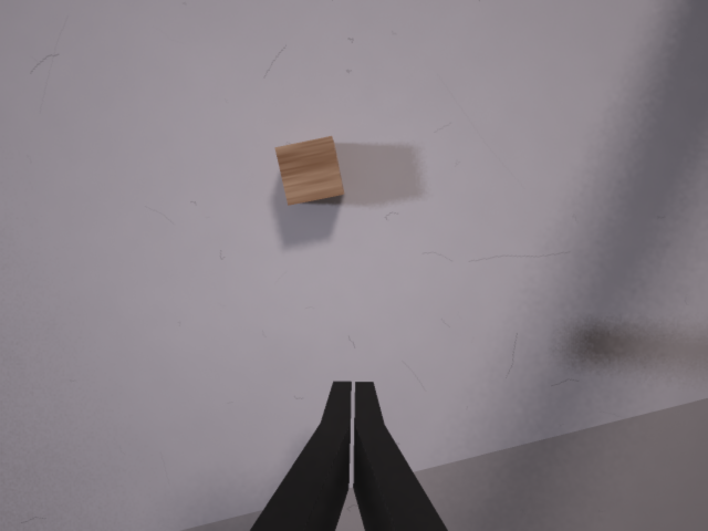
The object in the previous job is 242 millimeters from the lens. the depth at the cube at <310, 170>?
151 millimeters.

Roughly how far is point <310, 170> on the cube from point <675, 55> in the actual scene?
171 millimeters.

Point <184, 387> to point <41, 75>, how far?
161 millimeters.

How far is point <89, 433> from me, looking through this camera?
202 millimeters.

